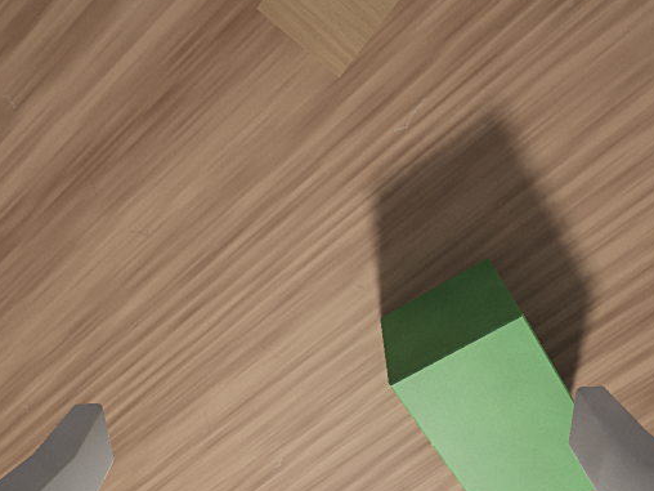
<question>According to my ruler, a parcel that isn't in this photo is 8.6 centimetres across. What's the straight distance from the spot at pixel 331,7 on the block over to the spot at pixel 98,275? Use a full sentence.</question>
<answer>From the spot at pixel 331,7 on the block to the spot at pixel 98,275 it is 18.1 centimetres.</answer>
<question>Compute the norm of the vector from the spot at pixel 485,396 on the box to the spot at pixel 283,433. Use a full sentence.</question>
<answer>The distance from the spot at pixel 485,396 on the box to the spot at pixel 283,433 is 13.6 centimetres.</answer>
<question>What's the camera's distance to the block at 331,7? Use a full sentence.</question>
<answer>The camera sees the block at 331,7 at a depth of 22.8 centimetres.</answer>
